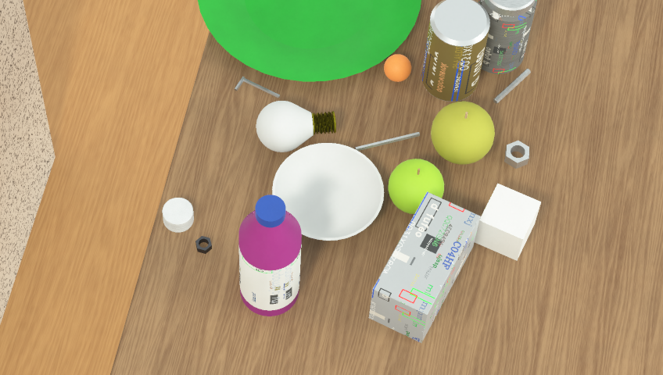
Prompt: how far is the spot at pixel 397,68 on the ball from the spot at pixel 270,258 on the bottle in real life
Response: 35 centimeters

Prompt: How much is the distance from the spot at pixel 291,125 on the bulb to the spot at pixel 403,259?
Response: 21 centimeters

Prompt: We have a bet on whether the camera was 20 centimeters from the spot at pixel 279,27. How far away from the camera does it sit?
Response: 202 centimeters

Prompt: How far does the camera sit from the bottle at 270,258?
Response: 173 centimeters

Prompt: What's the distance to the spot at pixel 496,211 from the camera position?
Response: 186 centimeters

